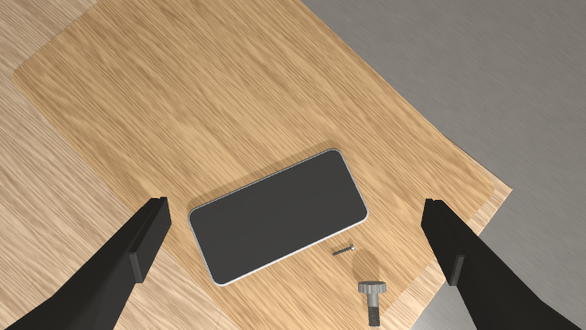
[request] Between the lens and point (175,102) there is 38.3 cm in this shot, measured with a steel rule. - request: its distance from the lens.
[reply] 38.3 cm, going by the figure you gave.
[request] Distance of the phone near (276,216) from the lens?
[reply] 35.8 cm.
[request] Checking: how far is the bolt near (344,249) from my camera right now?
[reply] The camera is 35.9 cm from the bolt near (344,249).
